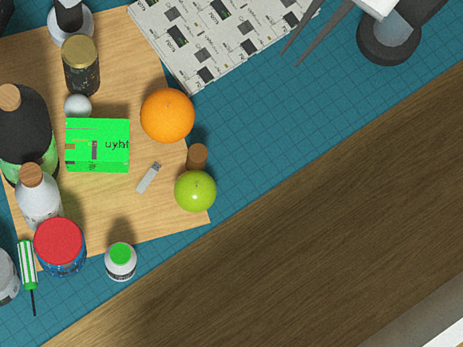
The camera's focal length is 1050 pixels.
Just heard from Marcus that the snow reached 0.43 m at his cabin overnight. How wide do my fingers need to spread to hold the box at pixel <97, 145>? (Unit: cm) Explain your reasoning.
Distance from the camera ≈ 153.0 cm
Edge pixels: (65, 144), (129, 145)
Size in pixels = √((129 − 65)² + (145 − 144)²) = 64 px
True size = distance from the camera × size in pixels / focal length = 153.0 × 64 / 1050 = 9.3 cm
